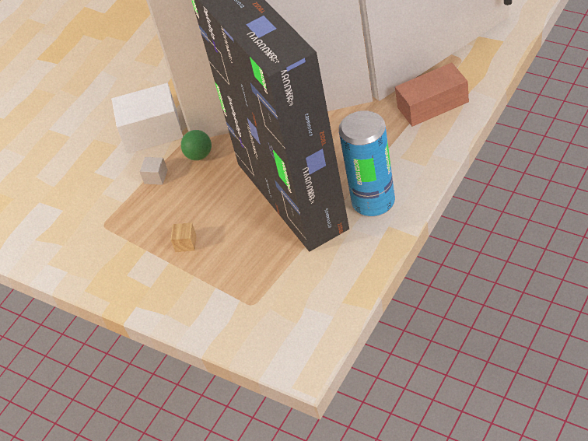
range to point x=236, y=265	1340 mm.
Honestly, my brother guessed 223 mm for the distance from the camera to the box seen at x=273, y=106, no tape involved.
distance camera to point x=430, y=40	1467 mm.
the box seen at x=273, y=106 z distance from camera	1159 mm.
